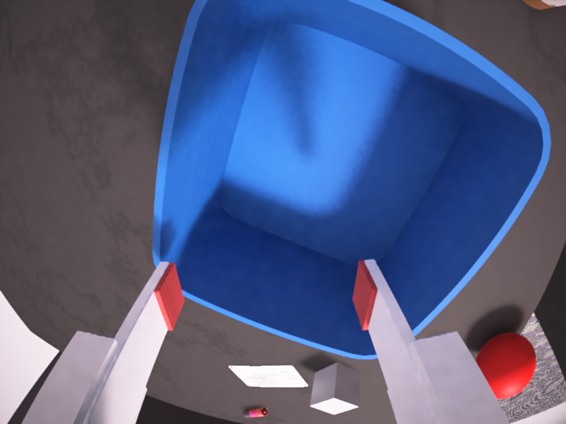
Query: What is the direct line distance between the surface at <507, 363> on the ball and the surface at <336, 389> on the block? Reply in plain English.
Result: That's roughly 162 mm.
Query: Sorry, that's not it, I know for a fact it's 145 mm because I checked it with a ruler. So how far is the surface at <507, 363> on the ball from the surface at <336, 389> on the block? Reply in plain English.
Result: Using the given value, 145 mm.
